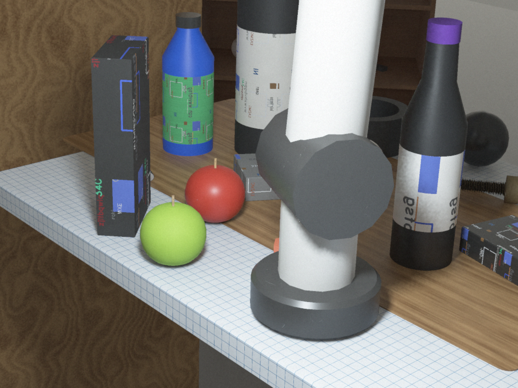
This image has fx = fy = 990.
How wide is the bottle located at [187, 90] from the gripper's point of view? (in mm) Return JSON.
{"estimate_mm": 60}
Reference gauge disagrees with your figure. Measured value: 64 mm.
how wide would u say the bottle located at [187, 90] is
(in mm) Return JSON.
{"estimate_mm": 64}
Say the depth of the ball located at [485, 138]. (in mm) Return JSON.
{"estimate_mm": 1226}
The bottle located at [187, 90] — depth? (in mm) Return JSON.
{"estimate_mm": 1233}
